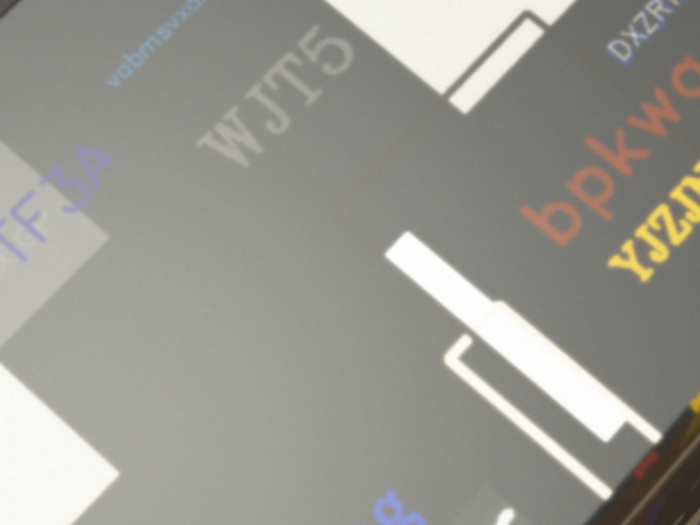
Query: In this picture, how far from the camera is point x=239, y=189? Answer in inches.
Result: Approx. 6 in
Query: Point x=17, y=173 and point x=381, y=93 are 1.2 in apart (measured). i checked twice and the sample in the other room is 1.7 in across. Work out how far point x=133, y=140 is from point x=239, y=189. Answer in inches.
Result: Approx. 0.4 in
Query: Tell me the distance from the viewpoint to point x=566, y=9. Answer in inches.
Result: Approx. 6.3 in
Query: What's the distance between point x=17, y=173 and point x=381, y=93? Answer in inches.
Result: 1.2 in
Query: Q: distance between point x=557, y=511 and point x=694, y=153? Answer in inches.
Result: Approx. 1.3 in
